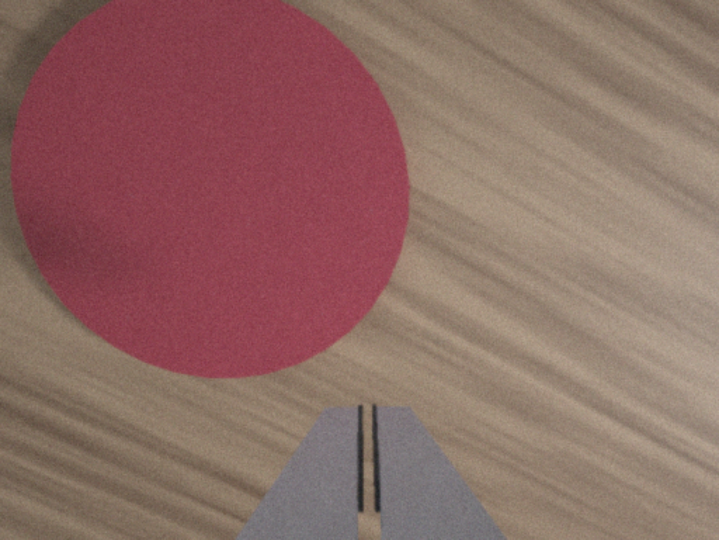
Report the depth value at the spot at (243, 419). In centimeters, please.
About 16.8 cm
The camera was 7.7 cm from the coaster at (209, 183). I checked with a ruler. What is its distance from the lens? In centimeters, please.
7.7 cm
